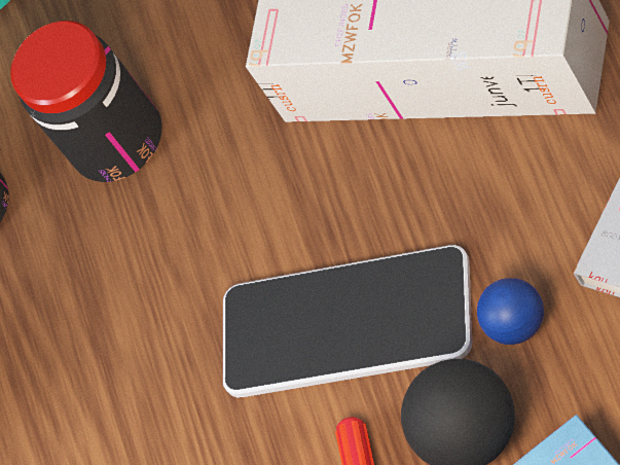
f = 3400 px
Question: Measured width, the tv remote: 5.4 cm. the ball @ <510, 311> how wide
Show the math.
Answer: Depth ≈ 201.2 cm
Endpoints: (477, 311), (543, 311)
Size in pixels = 543 - 477 = 66 px
Real size = depth · size in pixels / focal length = 201.2 · 66 / 3400 = 3.9 cm
